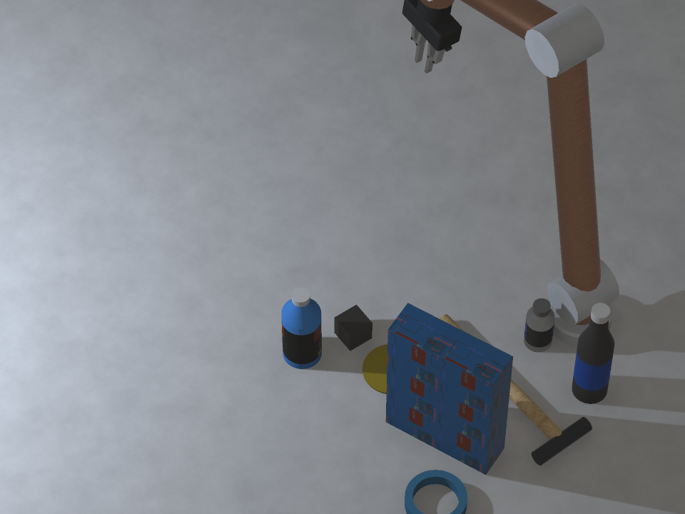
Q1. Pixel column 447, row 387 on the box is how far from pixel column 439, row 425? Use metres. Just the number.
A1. 0.12

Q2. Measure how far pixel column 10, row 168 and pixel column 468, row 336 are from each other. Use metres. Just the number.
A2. 1.01

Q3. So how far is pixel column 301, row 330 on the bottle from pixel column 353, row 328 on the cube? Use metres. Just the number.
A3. 0.12

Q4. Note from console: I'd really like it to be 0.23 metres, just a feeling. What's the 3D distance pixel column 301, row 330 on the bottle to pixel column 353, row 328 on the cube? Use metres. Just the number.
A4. 0.12

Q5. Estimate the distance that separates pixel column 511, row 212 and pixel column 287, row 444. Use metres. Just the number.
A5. 0.62

